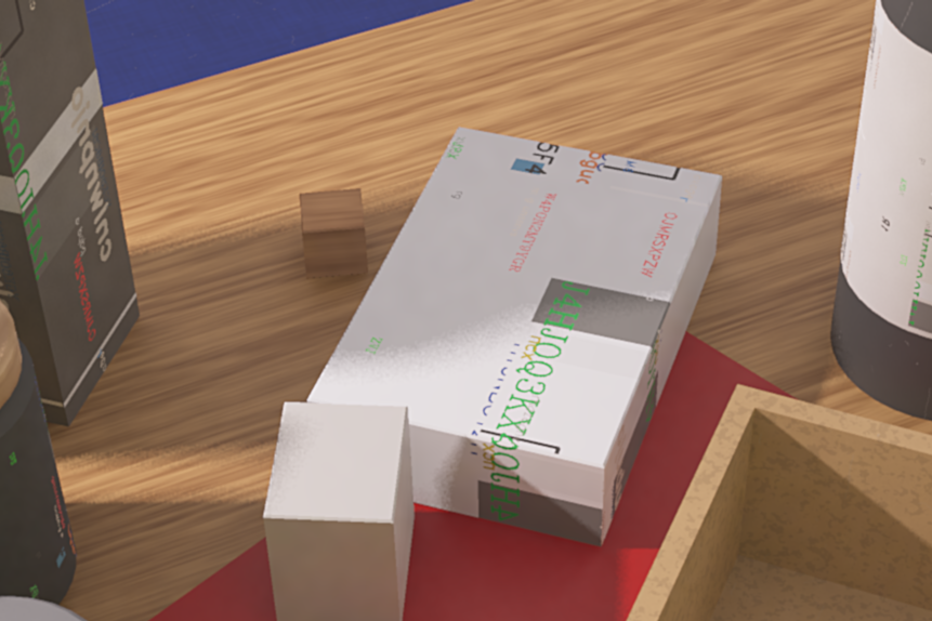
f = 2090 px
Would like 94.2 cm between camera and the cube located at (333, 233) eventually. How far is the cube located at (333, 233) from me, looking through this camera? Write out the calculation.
Real size ≈ 2.4 cm
Edges: (302, 235), (363, 230)
Apparent size = √((363 − 302)² + (235 − 230)²) = 61 px
Depth = focal length × real size / apparent size = 2090 × 2.4 / 61 = 82.2 cm
